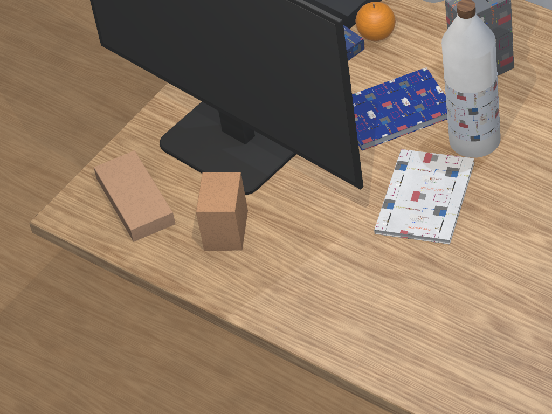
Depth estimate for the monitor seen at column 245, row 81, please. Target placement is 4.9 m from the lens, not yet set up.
3.53 m
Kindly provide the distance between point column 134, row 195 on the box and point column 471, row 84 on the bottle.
0.6 m
